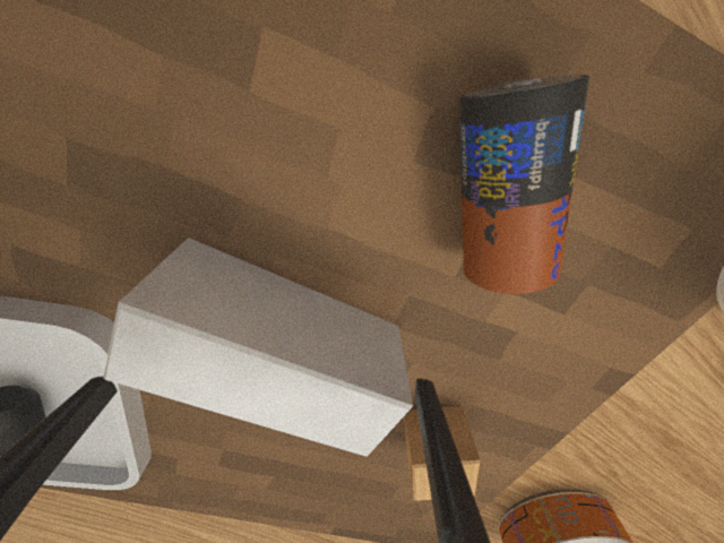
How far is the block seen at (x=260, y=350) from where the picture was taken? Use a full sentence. The distance from the camera to the block seen at (x=260, y=350) is 103 mm.
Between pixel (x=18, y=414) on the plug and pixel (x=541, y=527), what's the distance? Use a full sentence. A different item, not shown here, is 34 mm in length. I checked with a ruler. A straight line from pixel (x=18, y=414) on the plug to pixel (x=541, y=527) would be 310 mm long.
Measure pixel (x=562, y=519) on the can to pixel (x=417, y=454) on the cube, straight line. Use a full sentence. Measured point to point, pixel (x=562, y=519) on the can and pixel (x=417, y=454) on the cube are 142 mm apart.
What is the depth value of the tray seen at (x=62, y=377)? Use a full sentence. Seen from the camera, the tray seen at (x=62, y=377) lies at a depth of 164 mm.
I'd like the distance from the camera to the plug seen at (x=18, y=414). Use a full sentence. In camera coordinates, the plug seen at (x=18, y=414) has a depth of 154 mm.
